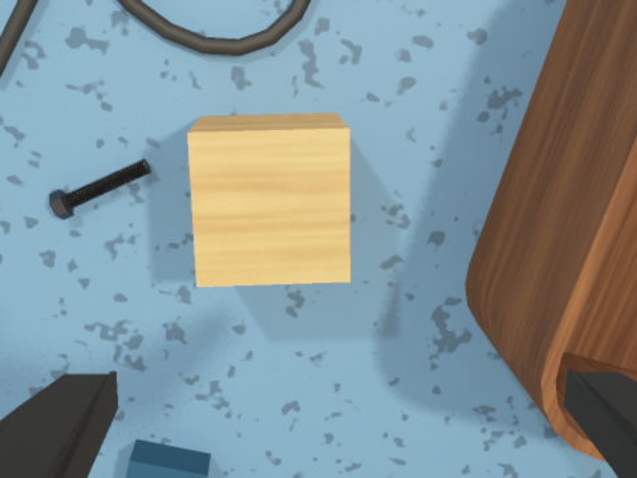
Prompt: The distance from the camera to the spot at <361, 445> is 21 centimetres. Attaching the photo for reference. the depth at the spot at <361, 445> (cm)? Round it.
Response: 21 centimetres.

